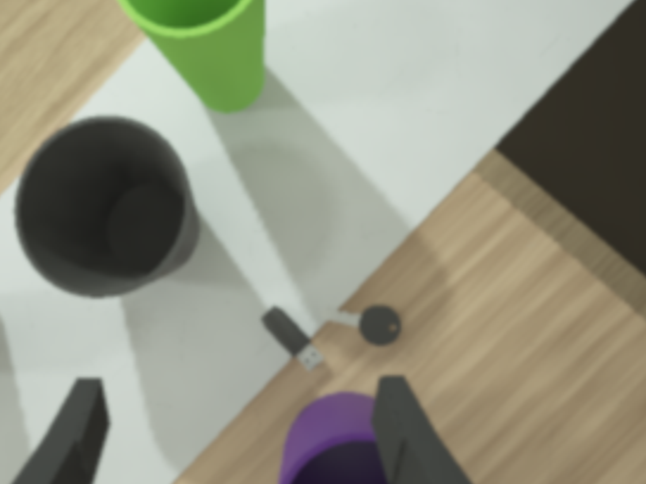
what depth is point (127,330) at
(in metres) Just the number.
0.292
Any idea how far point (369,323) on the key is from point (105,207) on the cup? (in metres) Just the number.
0.179
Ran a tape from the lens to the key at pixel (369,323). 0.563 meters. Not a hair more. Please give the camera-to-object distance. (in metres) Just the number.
0.563
